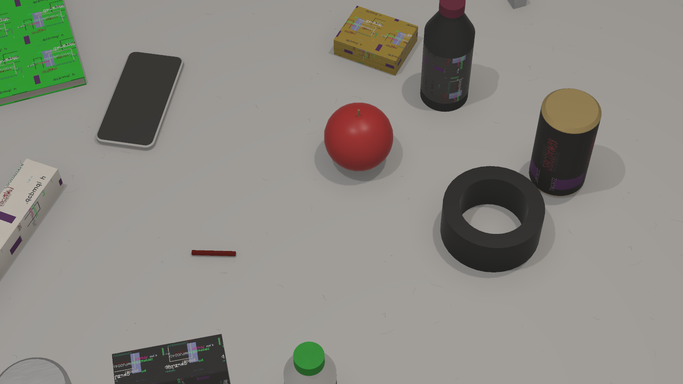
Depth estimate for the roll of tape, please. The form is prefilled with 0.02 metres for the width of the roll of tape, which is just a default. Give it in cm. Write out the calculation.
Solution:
Actual size ≈ 11.1 cm
Edge pixels: (442, 208), (541, 229)
Size in pixels = √((541 − 442)² + (229 − 208)²) = 101 px
Focal length ≈ 1150 px
Depth = focal length × actual size ÷ size in pixels = 1150 × 11.1 ÷ 101 = 126.4 cm
